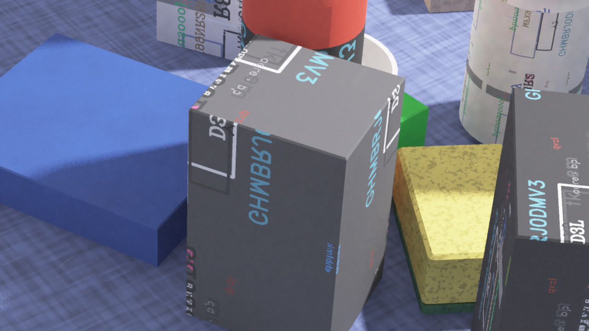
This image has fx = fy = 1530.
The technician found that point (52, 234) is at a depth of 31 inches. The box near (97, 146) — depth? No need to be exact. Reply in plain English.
The distance between the lens and the box near (97, 146) is 32 inches.
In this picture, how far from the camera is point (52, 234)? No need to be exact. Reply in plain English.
The range from the camera to point (52, 234) is 31 inches.
